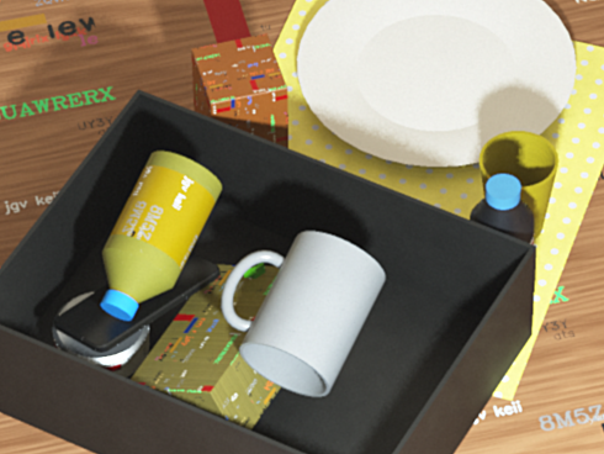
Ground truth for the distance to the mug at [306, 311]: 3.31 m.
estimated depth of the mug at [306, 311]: 3.31 m
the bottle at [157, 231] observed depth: 3.39 m
